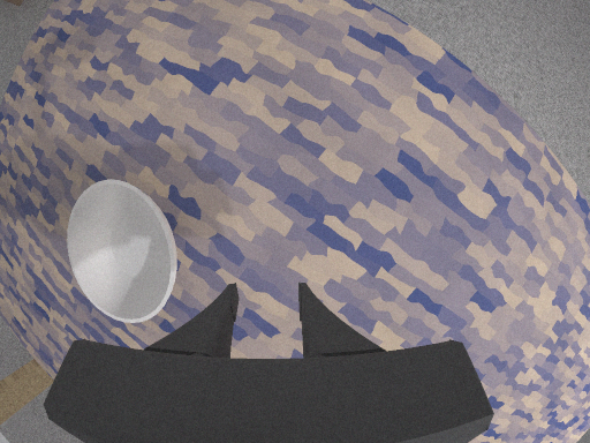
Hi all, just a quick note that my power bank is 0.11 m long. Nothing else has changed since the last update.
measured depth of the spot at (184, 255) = 0.203 m
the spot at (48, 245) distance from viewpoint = 0.215 m
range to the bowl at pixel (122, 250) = 0.202 m
